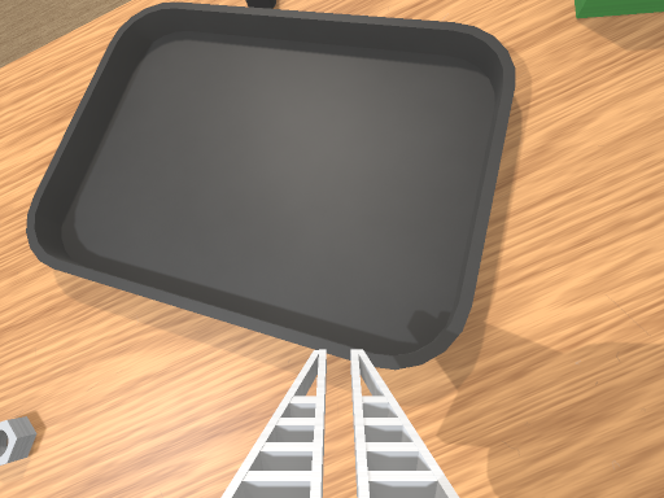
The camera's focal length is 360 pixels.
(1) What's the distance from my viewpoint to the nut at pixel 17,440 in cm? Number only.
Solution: 17.1
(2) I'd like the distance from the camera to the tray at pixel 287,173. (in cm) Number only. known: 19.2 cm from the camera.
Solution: 19.2
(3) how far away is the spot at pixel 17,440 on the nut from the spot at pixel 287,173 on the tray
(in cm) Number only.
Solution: 18.3
